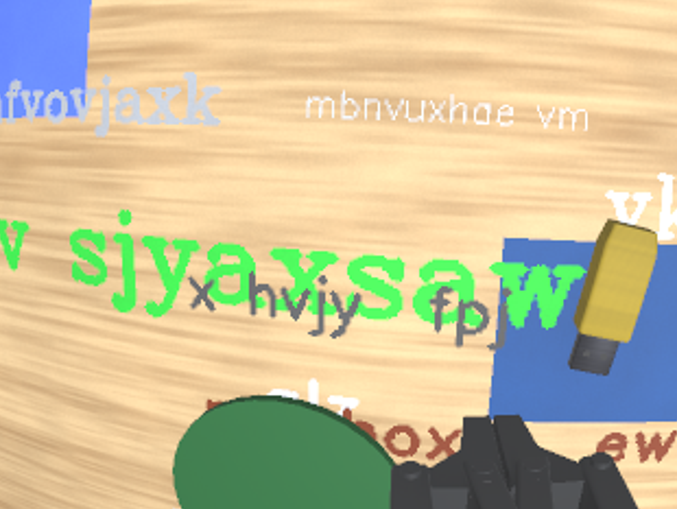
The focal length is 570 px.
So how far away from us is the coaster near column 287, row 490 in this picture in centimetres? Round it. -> 18 cm.
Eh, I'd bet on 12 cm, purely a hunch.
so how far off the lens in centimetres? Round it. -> 18 cm.
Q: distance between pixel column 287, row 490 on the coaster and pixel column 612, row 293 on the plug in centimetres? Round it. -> 12 cm.
